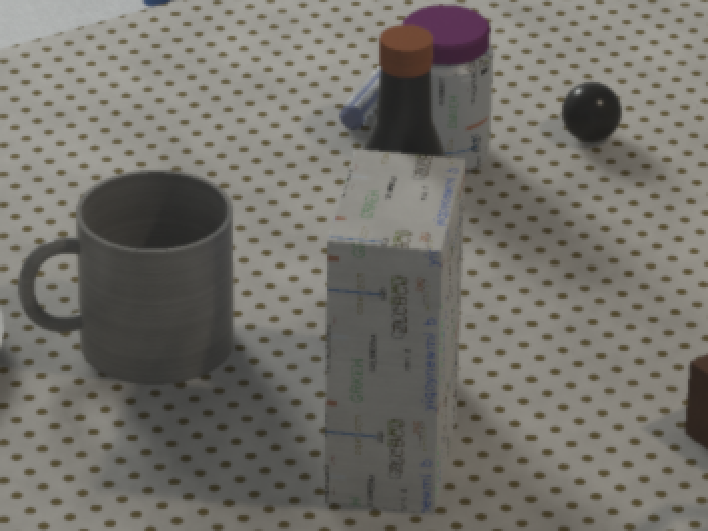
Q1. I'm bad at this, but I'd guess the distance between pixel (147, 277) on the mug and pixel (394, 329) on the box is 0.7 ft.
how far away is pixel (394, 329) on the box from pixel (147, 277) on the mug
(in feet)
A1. 0.6

